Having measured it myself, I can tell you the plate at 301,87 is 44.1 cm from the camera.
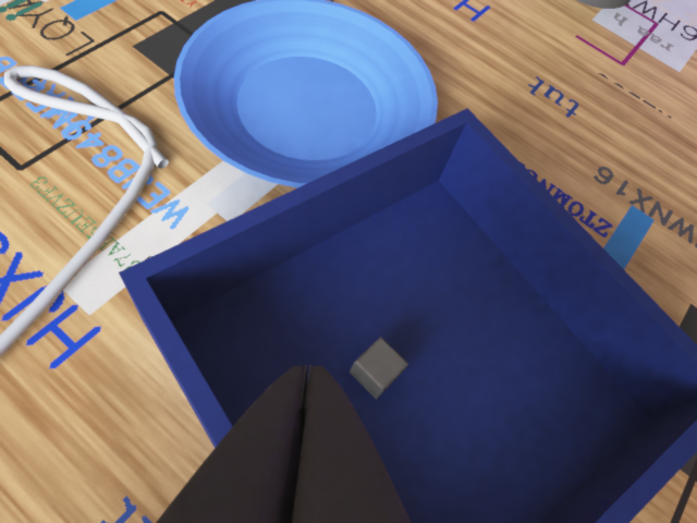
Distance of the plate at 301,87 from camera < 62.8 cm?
yes
